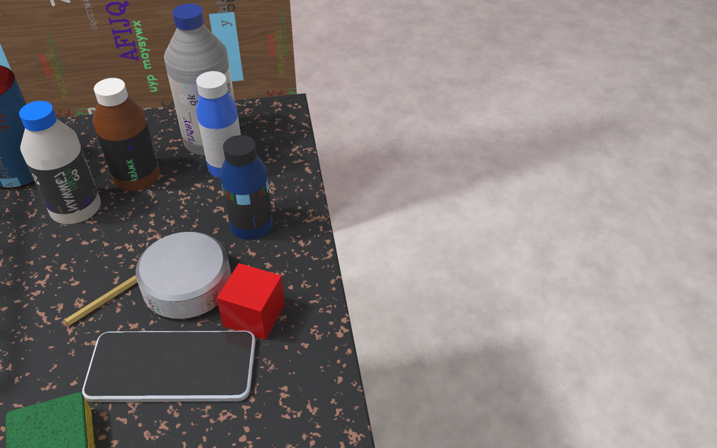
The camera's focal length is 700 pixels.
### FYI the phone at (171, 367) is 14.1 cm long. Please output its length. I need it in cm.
14.1 cm

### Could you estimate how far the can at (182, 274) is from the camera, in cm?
Roughly 64.3 cm

